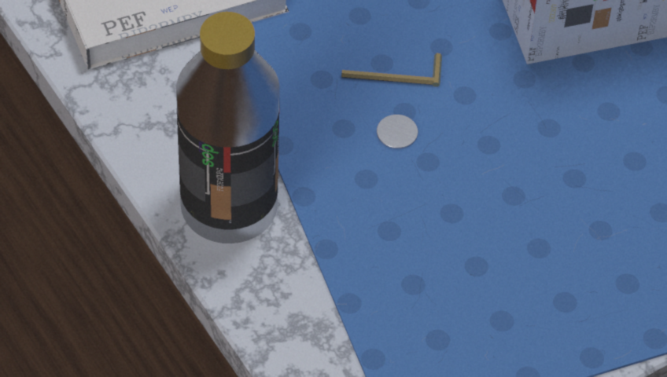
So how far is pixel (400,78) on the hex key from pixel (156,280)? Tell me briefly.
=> Straight line: 0.69 metres.
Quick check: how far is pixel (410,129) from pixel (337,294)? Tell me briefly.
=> Straight line: 0.13 metres.
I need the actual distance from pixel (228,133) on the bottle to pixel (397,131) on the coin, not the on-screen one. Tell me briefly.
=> Around 0.17 metres, point to point.
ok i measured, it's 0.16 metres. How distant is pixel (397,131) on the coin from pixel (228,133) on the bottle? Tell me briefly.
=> It comes to 0.16 metres.
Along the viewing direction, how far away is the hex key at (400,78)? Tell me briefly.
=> Depth: 1.46 metres.
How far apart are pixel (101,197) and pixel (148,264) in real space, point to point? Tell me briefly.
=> It comes to 0.08 metres.
